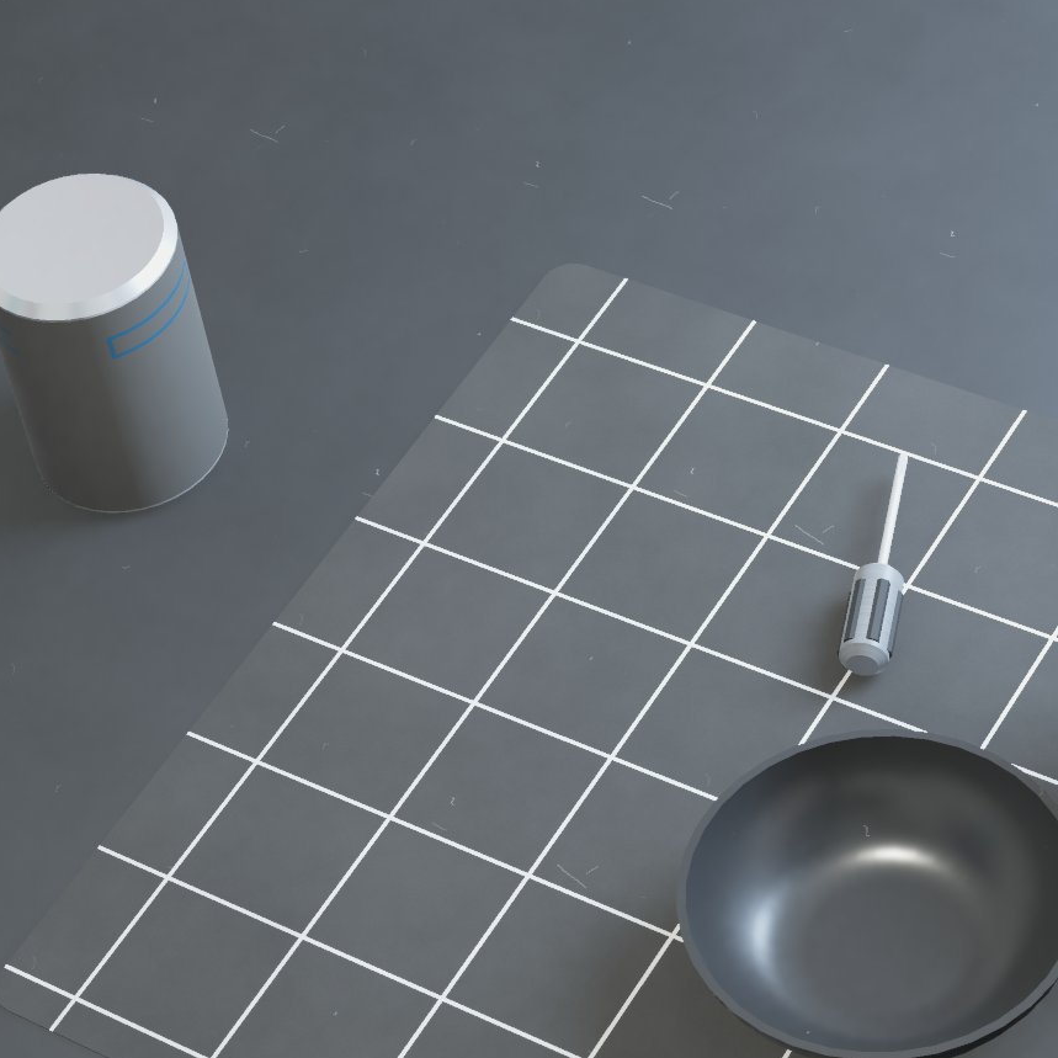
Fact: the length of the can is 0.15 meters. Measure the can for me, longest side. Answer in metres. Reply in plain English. Using the given value, 0.15 meters.
